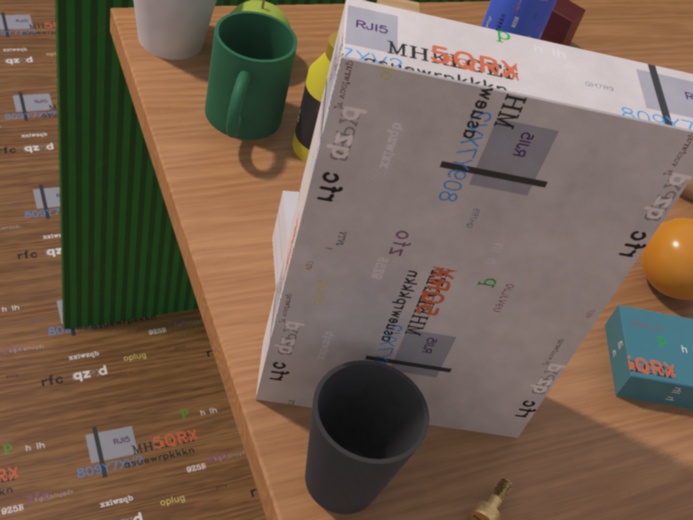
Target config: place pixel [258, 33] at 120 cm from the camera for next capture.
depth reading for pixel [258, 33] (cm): 82.6
